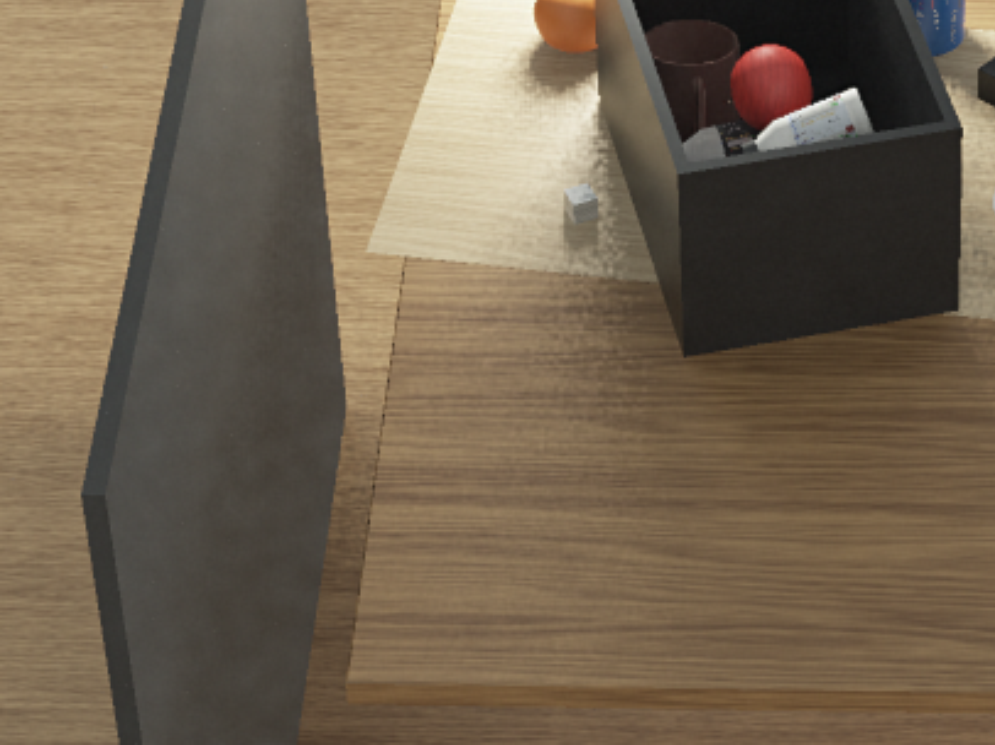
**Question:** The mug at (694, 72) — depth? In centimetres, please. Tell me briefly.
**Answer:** I'd estimate 430 cm.

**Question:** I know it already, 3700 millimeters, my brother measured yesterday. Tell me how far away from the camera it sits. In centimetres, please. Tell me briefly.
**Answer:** The camera is 370 cm from the mug at (694, 72).

